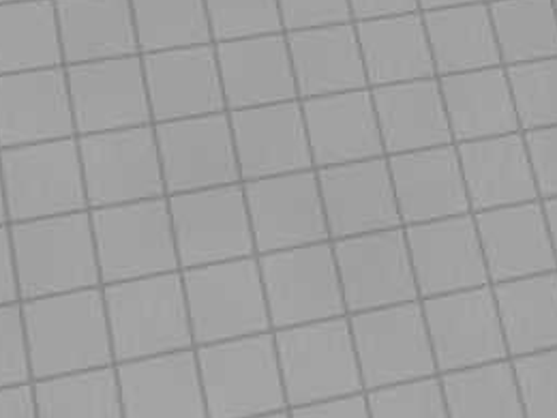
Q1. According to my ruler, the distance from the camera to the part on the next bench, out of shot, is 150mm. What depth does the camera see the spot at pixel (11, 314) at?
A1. ~229mm

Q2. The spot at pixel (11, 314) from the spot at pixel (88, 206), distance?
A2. ~24mm

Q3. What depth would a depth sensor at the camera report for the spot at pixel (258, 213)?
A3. ~238mm

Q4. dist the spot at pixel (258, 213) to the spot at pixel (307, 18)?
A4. ~44mm

